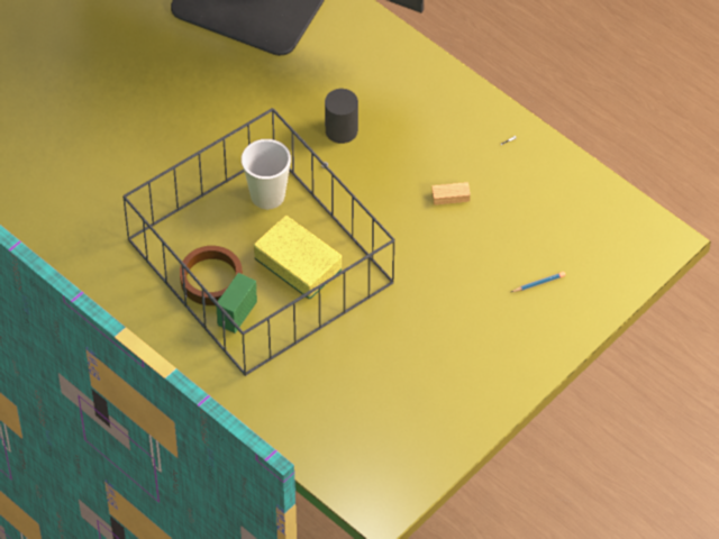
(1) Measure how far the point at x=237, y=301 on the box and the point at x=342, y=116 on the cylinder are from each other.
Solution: The segment joining the point at x=237, y=301 on the box and the point at x=342, y=116 on the cylinder has a length of 0.37 m.
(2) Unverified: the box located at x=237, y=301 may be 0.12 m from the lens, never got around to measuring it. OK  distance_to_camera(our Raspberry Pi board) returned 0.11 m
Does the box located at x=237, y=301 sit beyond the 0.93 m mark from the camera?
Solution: yes
